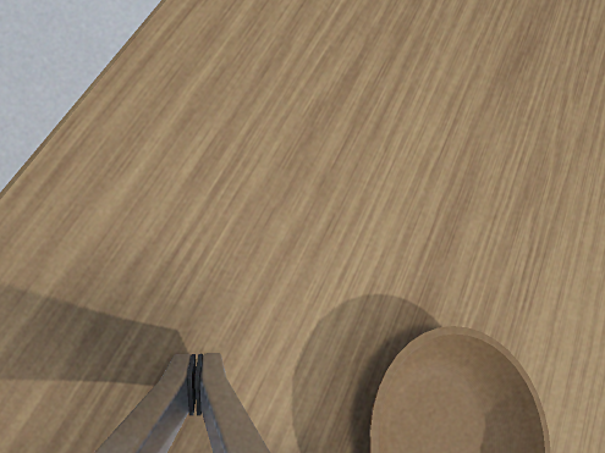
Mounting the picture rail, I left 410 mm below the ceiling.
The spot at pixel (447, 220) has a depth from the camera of 229 mm.
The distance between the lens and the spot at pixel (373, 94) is 228 mm.
